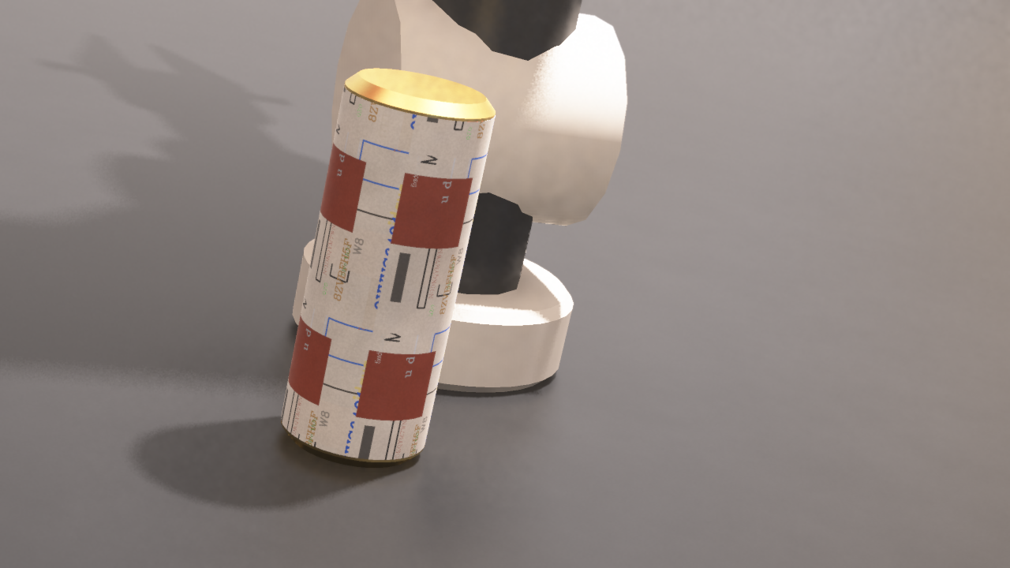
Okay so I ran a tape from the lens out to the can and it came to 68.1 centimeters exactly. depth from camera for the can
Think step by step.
Depth ~ 68.1 cm (given)
No estimate is needed, so the answer is 68.1 cm.
